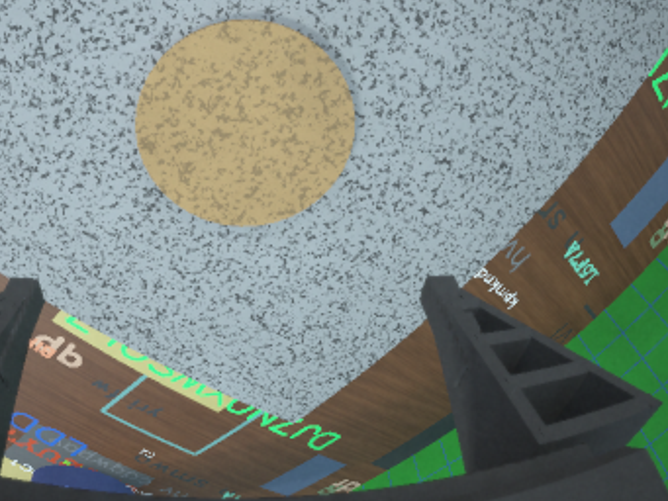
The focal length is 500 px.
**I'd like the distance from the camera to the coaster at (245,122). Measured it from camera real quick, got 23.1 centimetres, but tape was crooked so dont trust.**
~18.9 centimetres

